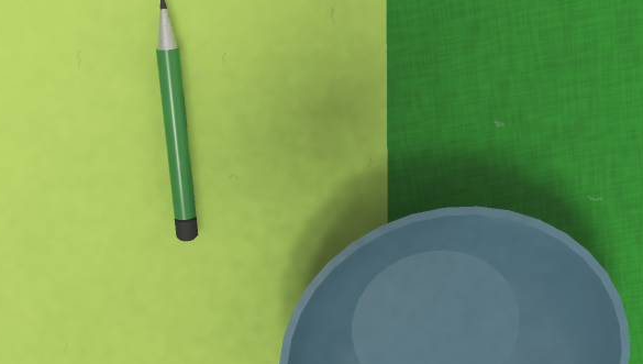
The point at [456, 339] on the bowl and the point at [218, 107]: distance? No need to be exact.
0.13 meters.
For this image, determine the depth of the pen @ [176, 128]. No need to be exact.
0.27 meters.
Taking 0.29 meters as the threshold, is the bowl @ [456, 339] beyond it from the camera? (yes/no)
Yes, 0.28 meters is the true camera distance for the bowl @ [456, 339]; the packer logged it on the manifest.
No.
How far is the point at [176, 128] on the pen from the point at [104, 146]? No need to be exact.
0.03 meters.
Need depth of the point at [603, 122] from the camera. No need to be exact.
0.26 meters.
